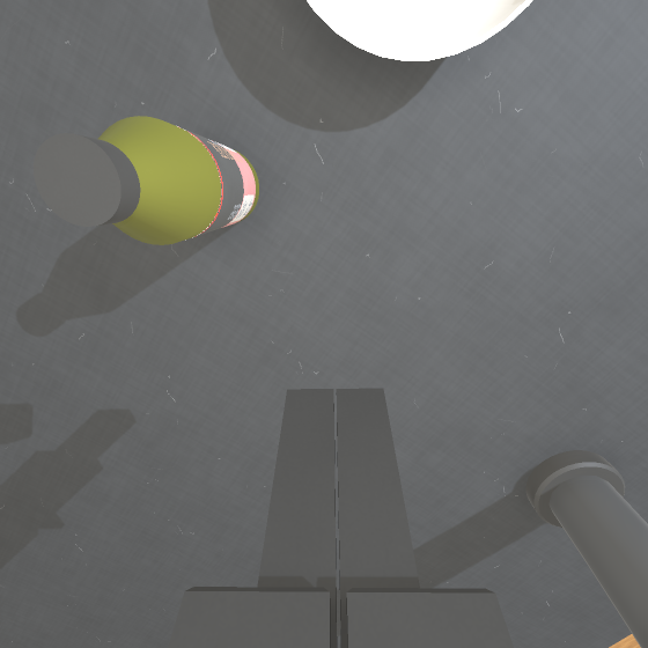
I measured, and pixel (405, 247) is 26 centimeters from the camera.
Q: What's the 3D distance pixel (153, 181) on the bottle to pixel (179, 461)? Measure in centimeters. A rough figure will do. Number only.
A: 29
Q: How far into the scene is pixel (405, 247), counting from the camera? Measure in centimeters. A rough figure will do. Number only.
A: 26
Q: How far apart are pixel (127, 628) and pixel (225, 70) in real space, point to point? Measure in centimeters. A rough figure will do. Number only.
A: 60
